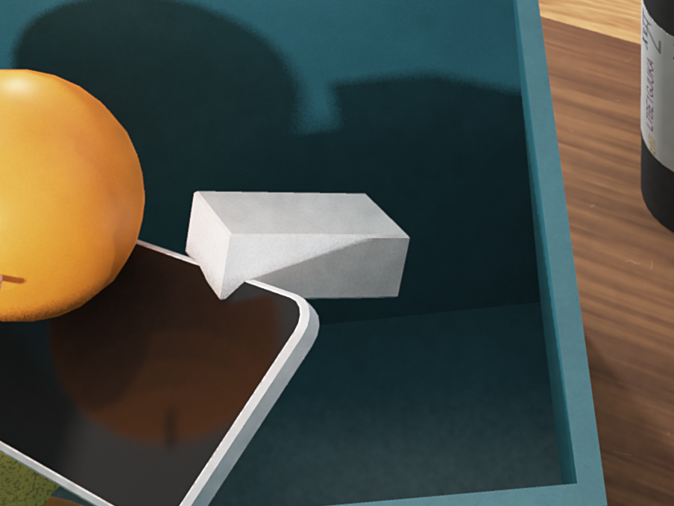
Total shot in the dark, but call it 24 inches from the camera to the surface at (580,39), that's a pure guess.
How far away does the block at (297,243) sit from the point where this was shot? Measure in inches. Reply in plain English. Roughly 17.1 inches from the viewpoint.
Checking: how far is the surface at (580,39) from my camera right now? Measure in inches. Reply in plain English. Close to 27.4 inches.
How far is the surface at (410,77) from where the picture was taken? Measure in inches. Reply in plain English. I'd estimate 19.9 inches.
